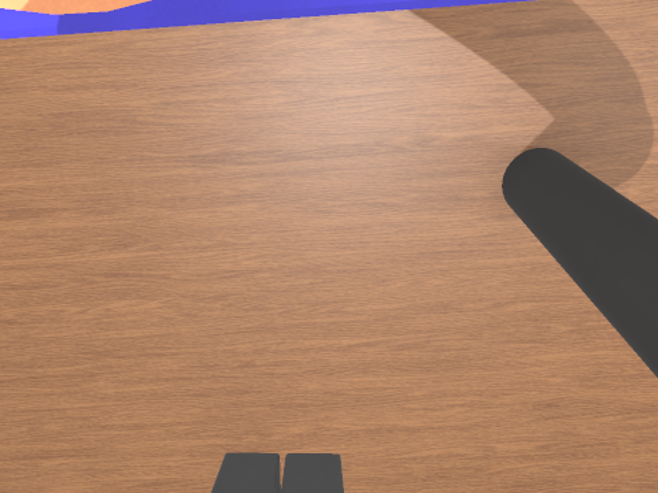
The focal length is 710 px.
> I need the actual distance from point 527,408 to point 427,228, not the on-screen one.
12.1 inches
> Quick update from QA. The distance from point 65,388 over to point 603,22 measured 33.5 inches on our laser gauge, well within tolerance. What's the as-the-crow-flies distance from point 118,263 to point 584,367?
25.7 inches
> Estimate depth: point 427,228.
36.3 inches
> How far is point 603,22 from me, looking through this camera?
33 inches
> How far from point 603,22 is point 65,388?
33.5 inches
